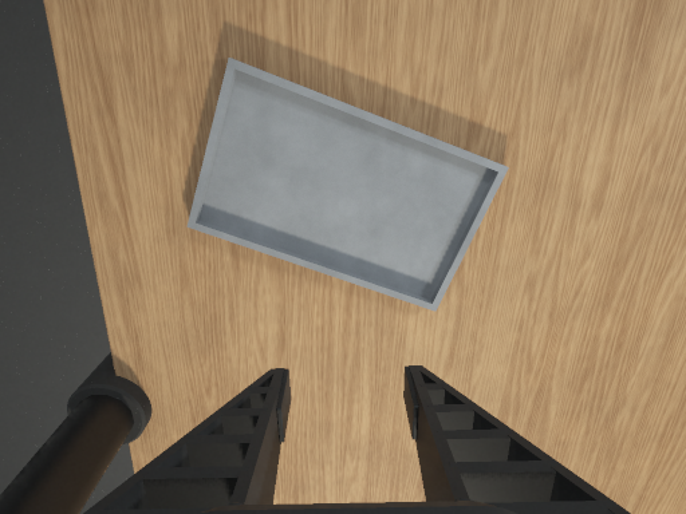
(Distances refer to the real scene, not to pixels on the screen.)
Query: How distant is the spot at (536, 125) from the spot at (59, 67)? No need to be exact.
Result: My estimate is 43 cm.
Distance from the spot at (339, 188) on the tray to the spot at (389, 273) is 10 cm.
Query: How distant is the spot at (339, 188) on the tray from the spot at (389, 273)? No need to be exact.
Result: 10 cm
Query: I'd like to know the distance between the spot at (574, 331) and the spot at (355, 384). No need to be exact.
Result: Straight line: 24 cm.
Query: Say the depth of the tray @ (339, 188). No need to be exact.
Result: The camera is 39 cm from the tray @ (339, 188).
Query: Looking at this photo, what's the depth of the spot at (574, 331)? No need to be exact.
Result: The camera is 45 cm from the spot at (574, 331).
